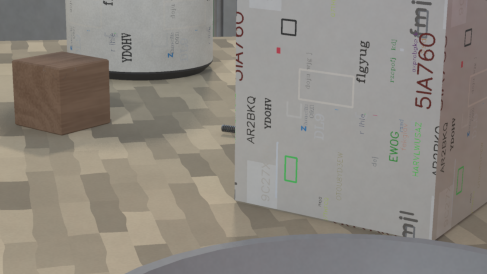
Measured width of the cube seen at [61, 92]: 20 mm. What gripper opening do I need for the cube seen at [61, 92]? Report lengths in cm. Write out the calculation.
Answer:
Actual size ≈ 2.0 cm (from the question)
No estimate is needed, so the answer is 2.0 cm.
